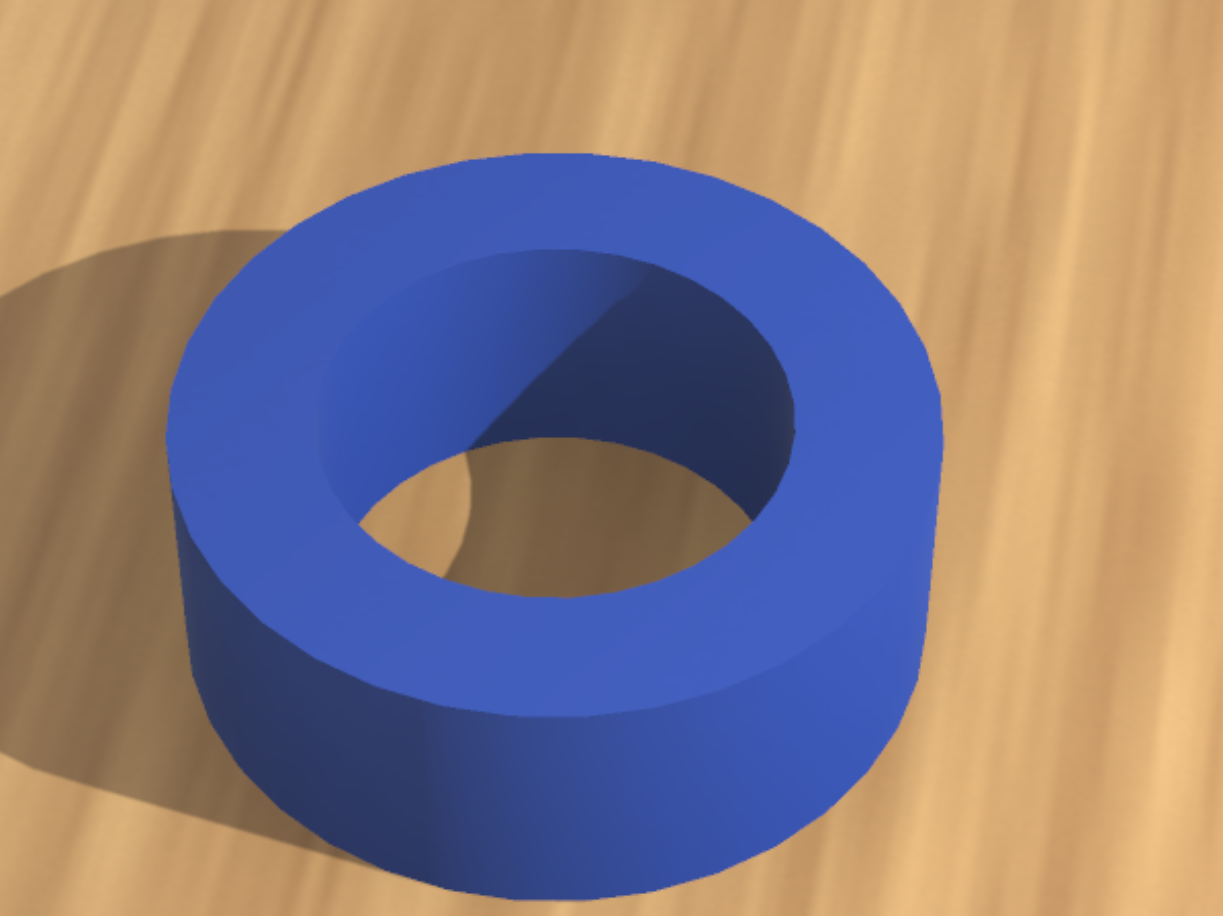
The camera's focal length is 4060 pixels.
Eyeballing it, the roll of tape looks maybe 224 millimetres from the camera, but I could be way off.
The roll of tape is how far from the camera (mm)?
253 millimetres
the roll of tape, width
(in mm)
49 millimetres
